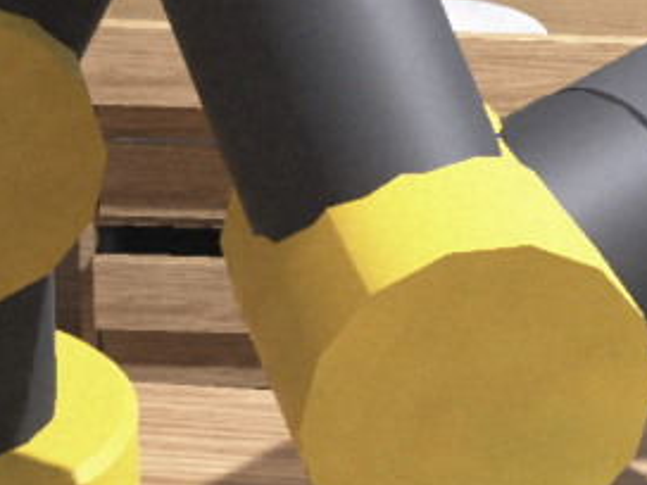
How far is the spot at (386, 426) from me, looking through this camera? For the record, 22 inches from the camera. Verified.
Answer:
22 inches, going by the figure you gave.
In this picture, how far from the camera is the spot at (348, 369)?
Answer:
That's 21.6 inches.
